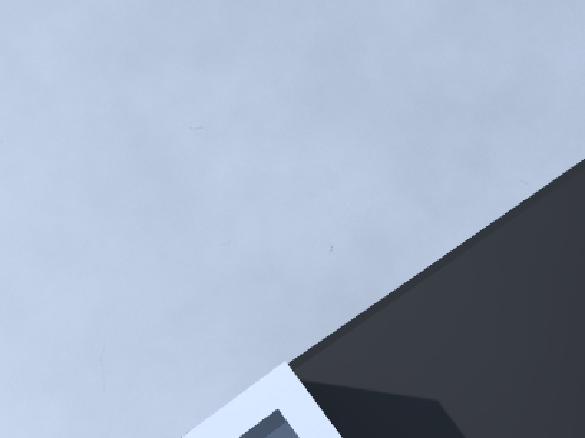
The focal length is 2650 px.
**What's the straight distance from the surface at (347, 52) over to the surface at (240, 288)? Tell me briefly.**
117 millimeters

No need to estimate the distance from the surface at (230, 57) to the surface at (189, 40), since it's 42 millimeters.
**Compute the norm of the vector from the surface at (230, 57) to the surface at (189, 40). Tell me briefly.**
From what you told me, 42 millimeters.

